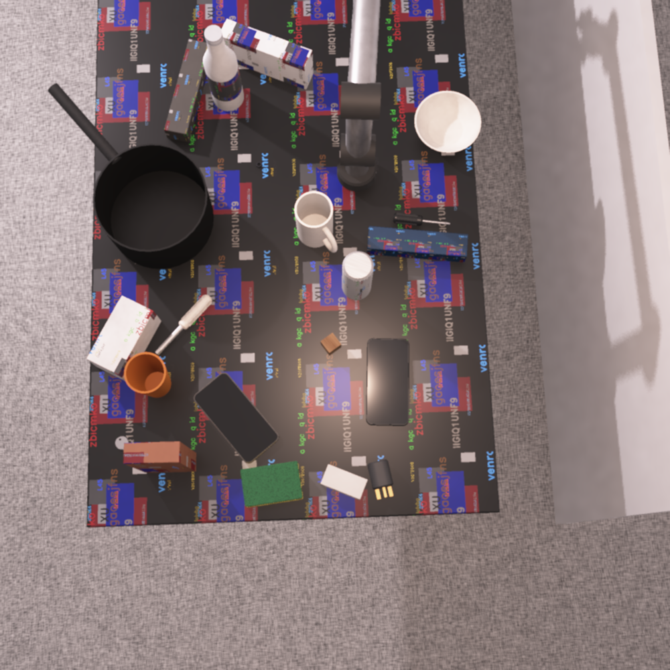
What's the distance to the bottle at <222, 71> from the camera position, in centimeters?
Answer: 169
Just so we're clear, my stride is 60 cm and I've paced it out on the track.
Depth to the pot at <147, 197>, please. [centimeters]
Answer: 179
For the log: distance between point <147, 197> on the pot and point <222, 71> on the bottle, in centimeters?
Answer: 28
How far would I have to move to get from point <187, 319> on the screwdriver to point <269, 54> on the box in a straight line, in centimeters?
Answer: 51
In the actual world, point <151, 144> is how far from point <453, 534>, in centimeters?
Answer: 128
